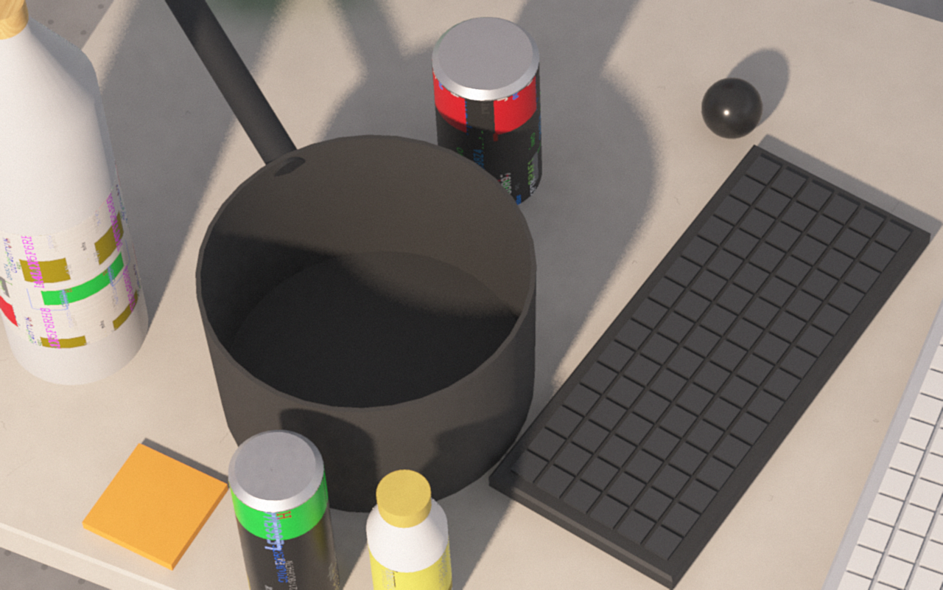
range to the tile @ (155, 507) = 1.79 m
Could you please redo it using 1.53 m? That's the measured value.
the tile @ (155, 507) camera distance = 1.53 m
